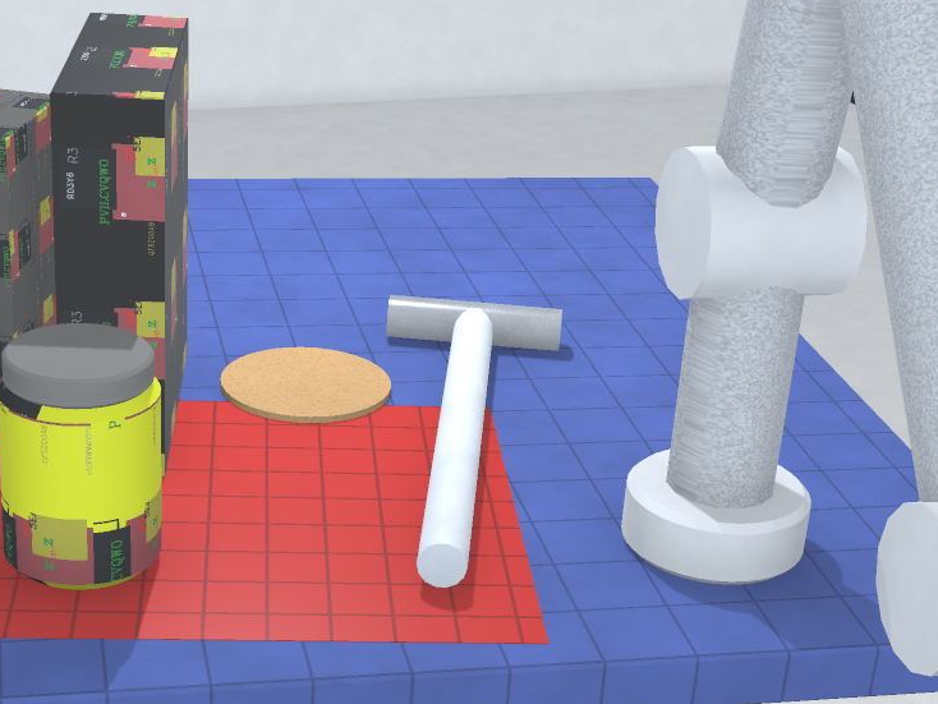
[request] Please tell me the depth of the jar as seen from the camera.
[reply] 0.871 meters.
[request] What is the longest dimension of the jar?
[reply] 0.126 meters.
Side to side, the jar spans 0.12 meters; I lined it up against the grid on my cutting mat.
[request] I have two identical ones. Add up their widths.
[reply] 0.24 meters.
